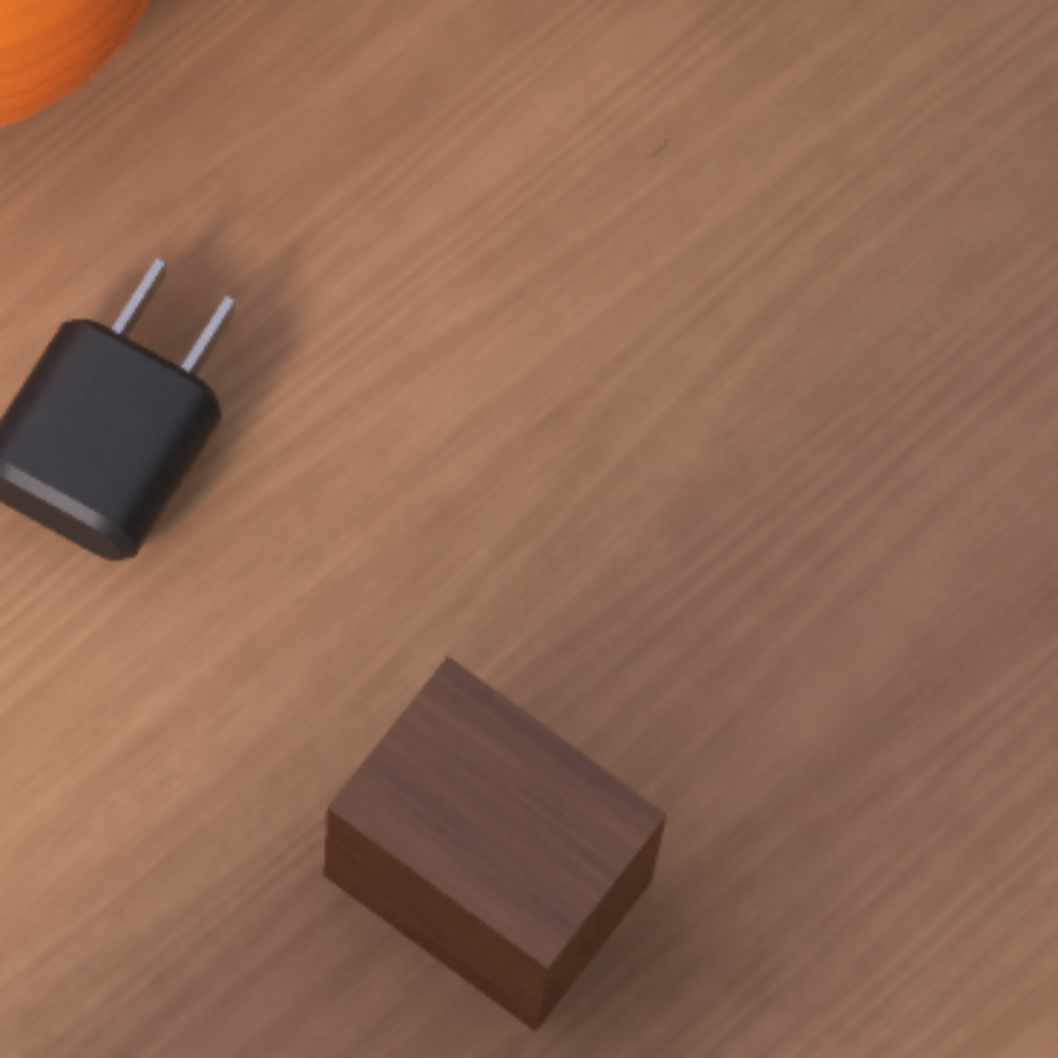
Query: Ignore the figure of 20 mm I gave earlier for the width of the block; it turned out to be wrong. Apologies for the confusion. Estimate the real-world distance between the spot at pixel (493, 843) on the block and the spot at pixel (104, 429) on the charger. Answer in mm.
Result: 95 mm
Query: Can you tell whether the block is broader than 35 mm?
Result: yes
